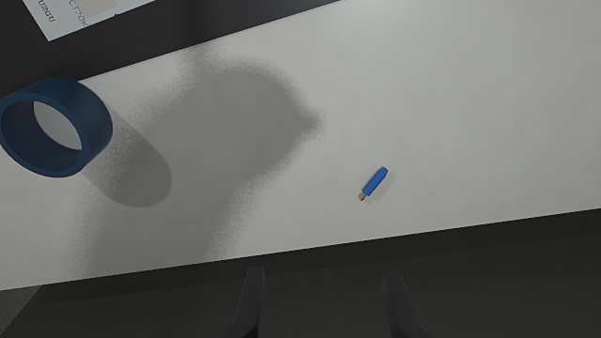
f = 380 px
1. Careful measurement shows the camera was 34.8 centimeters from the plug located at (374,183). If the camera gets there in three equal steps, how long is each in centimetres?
11.6
